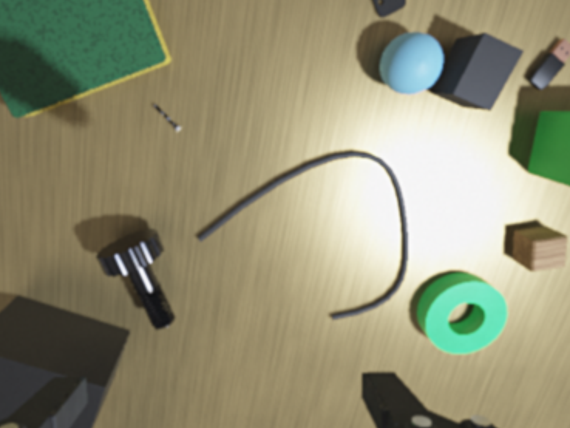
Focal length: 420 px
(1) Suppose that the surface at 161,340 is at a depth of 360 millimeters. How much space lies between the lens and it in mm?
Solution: 360 millimeters.
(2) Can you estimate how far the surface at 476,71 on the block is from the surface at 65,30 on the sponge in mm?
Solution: I get 262 millimeters.
